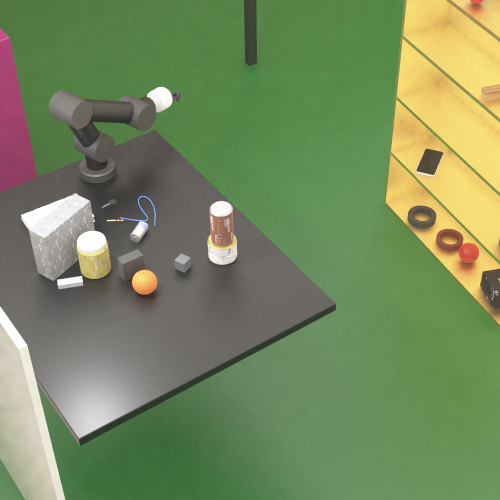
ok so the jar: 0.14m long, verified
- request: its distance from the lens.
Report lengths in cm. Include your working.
Physical span ≈ 14.0 cm (given)
Endpoints: (89, 231), (97, 278)
Span in pixels = √((97 − 89)² + (278 − 231)²) = 48 px
Focal length ≈ 1020 px
Distance = focal length × physical span / span in pixels = 1020 × 14.0 / 48 = 297.5 cm
